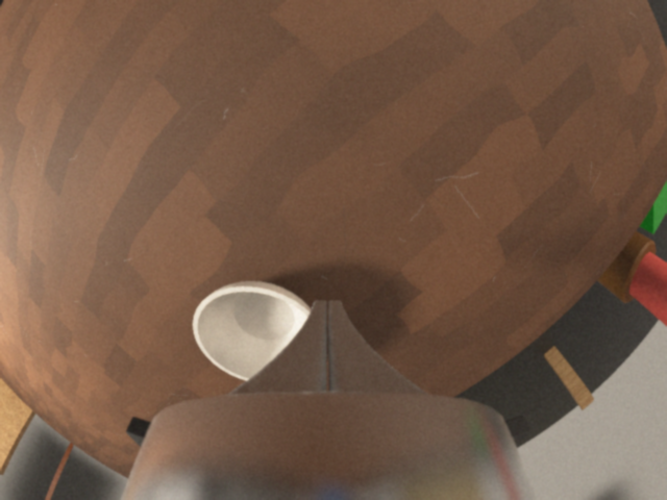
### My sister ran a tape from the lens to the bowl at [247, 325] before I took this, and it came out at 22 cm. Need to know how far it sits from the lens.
22 cm

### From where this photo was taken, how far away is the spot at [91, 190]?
16.3 cm

